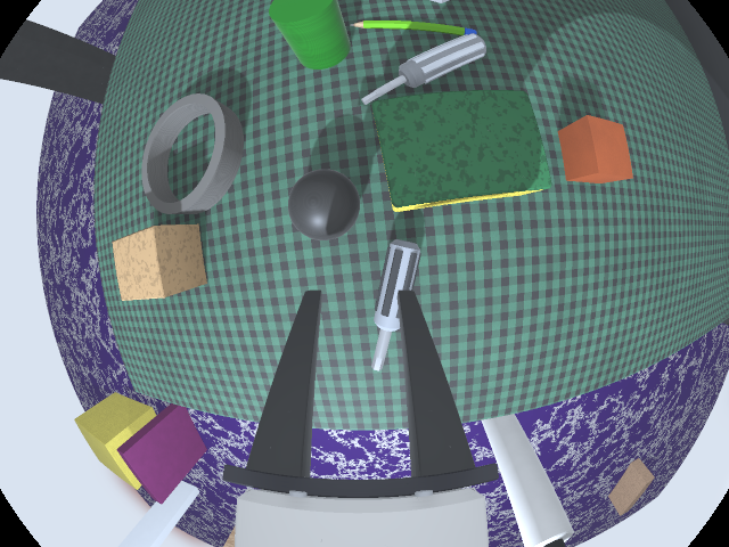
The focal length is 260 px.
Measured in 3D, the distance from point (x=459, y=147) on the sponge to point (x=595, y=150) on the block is 9.1 centimeters.
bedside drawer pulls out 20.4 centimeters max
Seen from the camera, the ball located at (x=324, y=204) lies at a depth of 12.2 centimeters.
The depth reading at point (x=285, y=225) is 16.6 centimeters.
